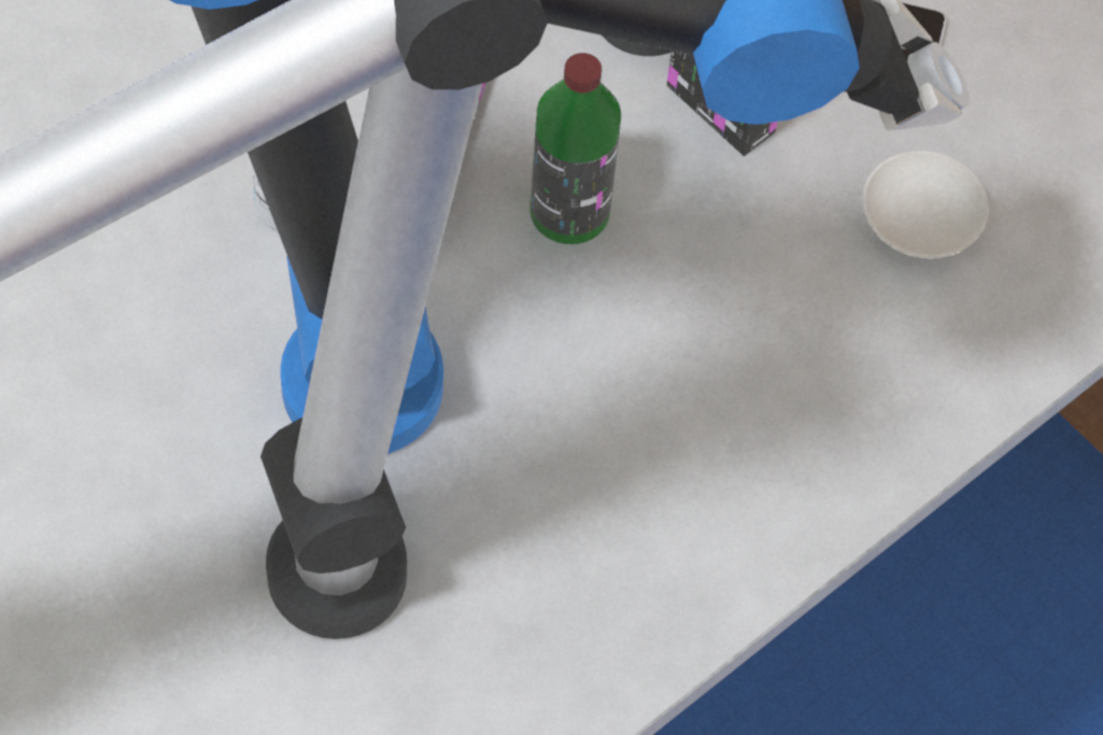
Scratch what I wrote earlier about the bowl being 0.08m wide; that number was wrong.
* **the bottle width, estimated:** 0.07m.
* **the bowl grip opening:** 0.11m.
